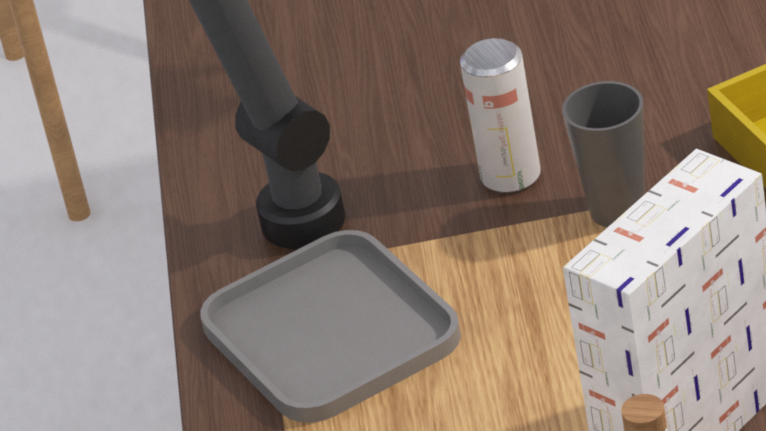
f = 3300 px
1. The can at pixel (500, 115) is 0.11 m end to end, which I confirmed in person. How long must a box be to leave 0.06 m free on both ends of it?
0.23 m
